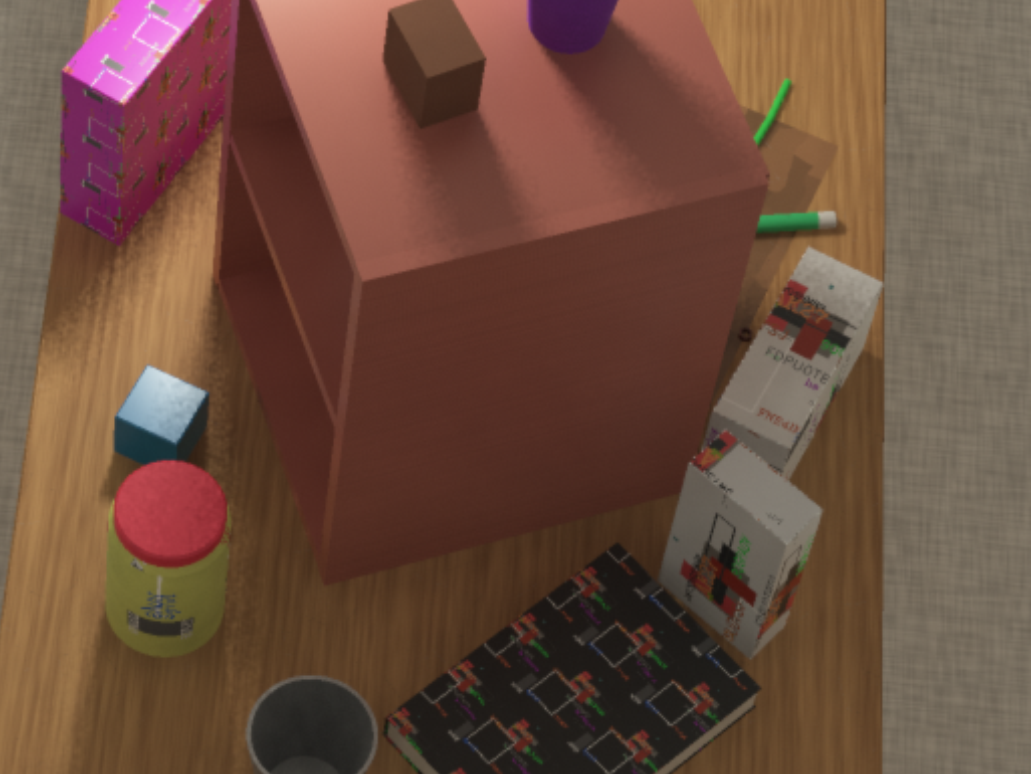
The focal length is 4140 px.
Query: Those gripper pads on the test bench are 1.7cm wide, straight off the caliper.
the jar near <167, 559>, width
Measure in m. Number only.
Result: 0.08
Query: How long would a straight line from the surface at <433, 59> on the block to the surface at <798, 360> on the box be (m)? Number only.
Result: 0.47
